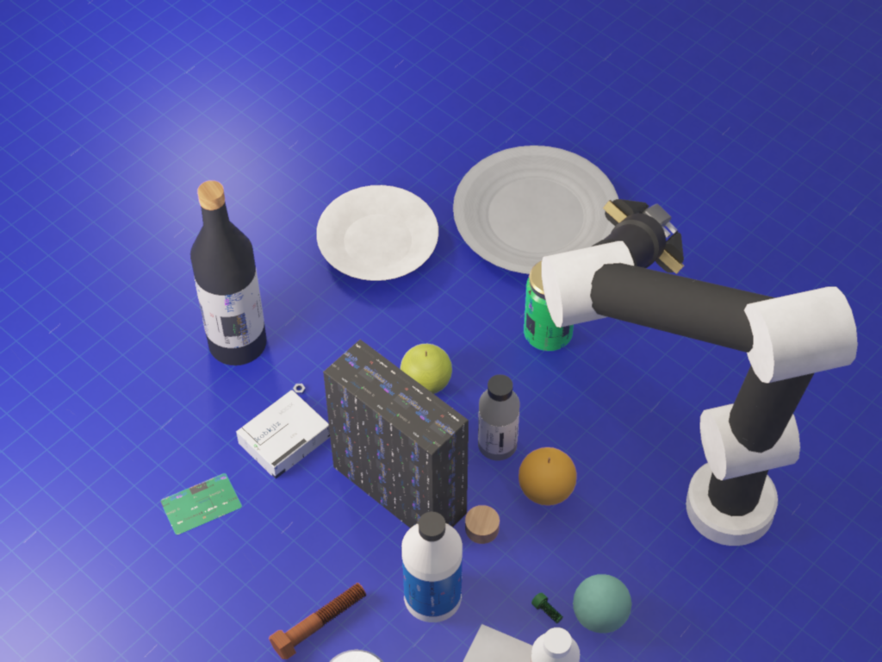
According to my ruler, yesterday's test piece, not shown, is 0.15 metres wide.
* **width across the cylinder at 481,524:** 0.04 metres
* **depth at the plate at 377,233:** 2.26 metres
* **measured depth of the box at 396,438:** 1.86 metres
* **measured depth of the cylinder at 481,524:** 1.98 metres
